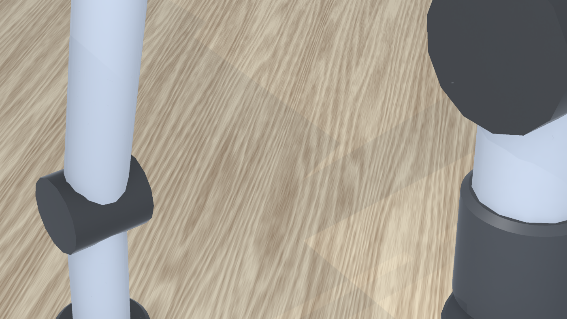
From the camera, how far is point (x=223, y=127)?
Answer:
115 centimetres
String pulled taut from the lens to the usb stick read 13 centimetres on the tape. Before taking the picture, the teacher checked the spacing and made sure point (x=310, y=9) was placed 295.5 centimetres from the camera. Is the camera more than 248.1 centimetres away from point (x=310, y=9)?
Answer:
yep
